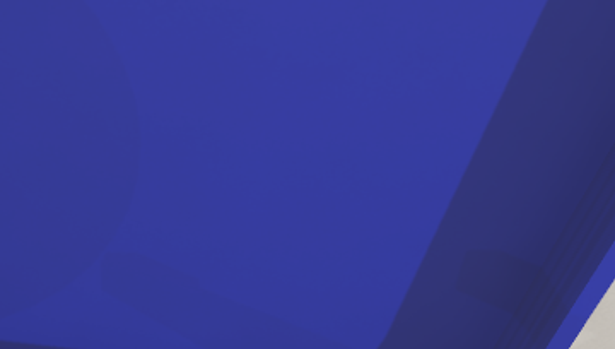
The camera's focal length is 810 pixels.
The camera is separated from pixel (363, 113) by 14.7 cm.
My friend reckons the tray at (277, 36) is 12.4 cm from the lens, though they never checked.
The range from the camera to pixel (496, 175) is 16 cm.
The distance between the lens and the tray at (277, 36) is 13.5 cm.
